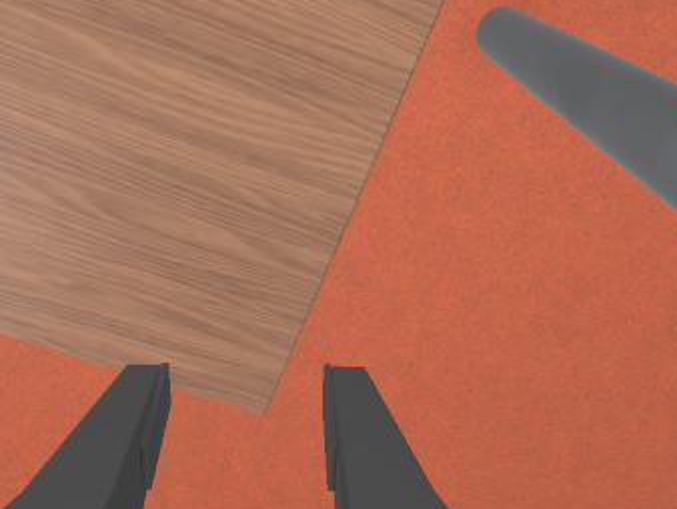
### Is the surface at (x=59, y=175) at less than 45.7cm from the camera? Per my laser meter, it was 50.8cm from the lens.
no

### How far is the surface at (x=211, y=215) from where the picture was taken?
52.5cm

